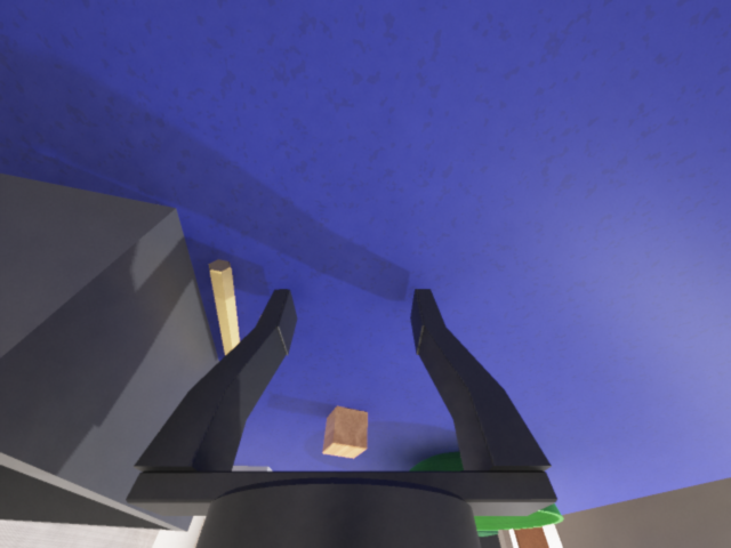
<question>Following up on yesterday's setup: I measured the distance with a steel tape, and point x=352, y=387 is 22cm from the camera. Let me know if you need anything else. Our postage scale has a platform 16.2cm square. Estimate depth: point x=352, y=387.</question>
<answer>That's 22cm.</answer>
